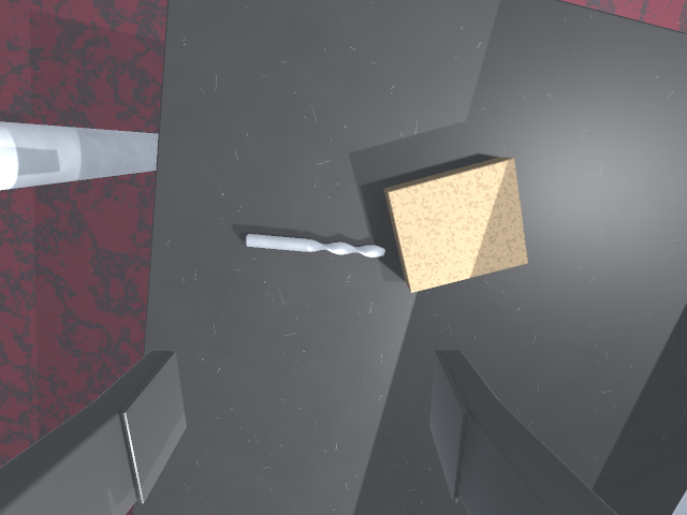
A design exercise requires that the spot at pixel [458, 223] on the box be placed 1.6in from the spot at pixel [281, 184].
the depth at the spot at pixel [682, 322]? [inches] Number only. 15.5
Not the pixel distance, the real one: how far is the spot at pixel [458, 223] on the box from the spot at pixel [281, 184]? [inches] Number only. 6.5
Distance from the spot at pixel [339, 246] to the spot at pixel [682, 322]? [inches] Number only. 14.7
